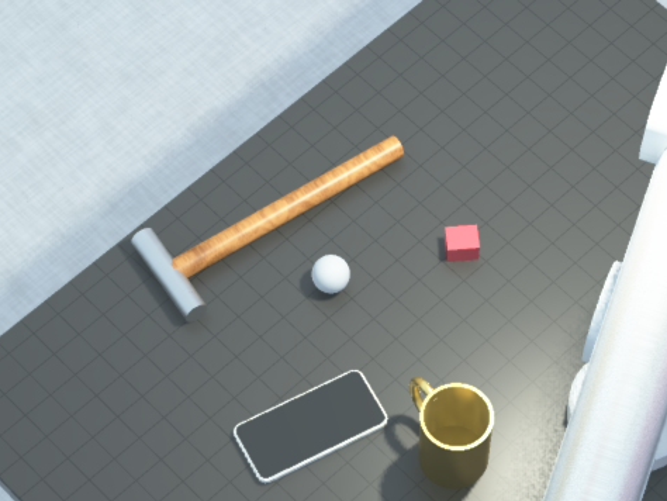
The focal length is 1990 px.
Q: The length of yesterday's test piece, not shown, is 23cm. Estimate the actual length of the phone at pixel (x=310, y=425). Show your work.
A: Depth ~ 201.7 cm
Opposite edges: (246, 457), (373, 396)
Span in pixels = sqrt((373 - 246)**2 + (457 - 396)**2) = 141 px
Physical span = depth * span in pixels / focal length = 201.7 * 141 / 1990 = 14.3 cm
